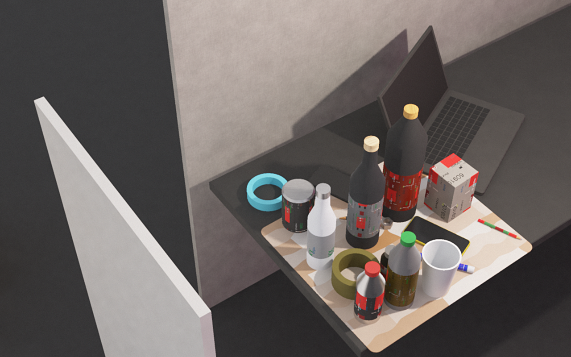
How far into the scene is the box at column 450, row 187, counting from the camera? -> The box at column 450, row 187 sits about 190 centimetres away.
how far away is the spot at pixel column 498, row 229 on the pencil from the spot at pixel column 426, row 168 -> Approximately 24 centimetres.
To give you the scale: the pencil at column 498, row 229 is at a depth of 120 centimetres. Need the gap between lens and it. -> 120 centimetres, as you mentioned.
